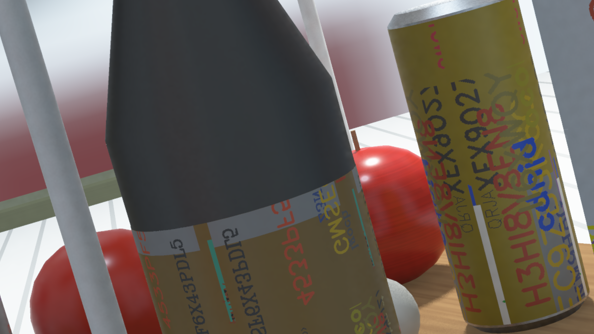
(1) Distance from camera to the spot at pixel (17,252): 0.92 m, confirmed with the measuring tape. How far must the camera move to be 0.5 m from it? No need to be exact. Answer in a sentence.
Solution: That would be 0.42 m.
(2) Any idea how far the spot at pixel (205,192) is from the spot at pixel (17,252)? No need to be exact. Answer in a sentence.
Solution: Measured in 3D, the distance from the spot at pixel (205,192) to the spot at pixel (17,252) is 0.71 m.
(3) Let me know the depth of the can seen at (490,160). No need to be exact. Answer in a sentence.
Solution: The distance from the camera to the can seen at (490,160) is 0.39 m.
